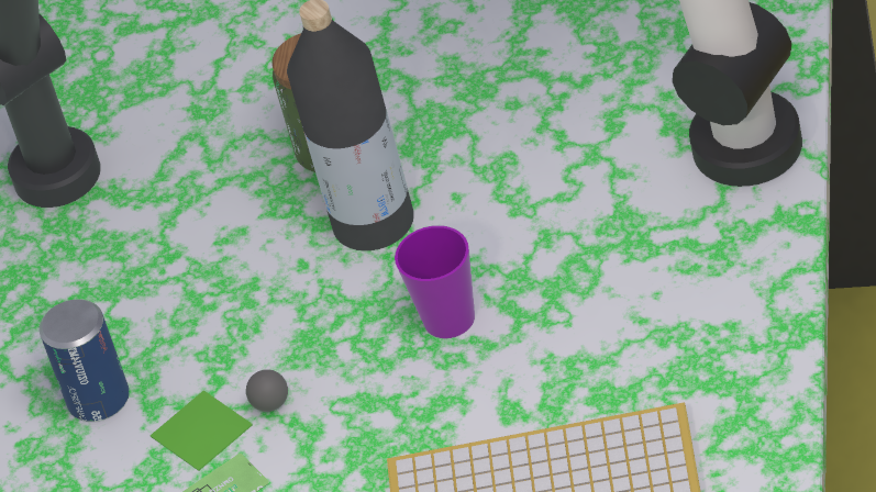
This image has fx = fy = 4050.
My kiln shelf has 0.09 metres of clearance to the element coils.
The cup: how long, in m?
approximately 0.11 metres
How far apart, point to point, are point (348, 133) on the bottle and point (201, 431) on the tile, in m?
approximately 0.34 metres
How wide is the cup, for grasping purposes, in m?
approximately 0.07 metres
